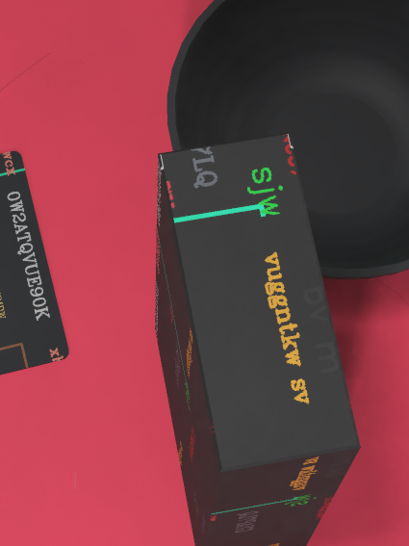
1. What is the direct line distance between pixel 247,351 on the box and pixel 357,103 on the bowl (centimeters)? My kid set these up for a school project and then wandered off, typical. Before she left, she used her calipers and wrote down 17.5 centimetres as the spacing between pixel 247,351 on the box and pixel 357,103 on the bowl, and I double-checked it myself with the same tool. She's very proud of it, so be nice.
17.5
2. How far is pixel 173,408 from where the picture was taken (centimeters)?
44.2
